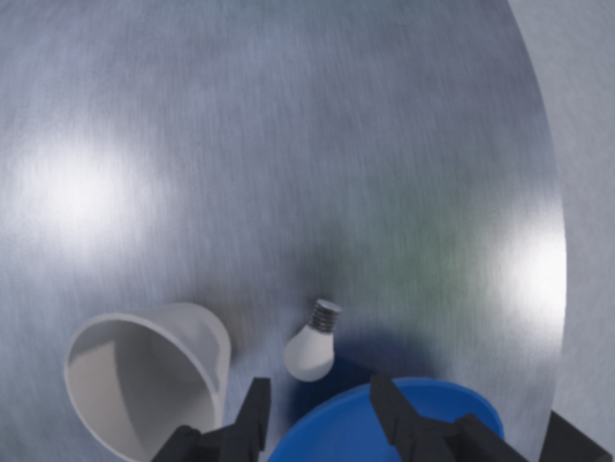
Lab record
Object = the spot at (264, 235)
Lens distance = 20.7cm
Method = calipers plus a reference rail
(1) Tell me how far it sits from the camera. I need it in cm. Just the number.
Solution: 20.7
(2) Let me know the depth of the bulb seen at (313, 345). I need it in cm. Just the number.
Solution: 18.1
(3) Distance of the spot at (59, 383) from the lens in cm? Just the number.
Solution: 20.4
